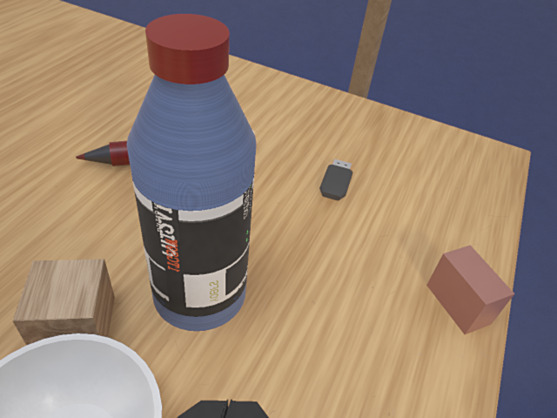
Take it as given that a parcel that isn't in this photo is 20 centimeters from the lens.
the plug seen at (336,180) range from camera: 35.5 centimeters
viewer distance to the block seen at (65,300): 22.8 centimeters
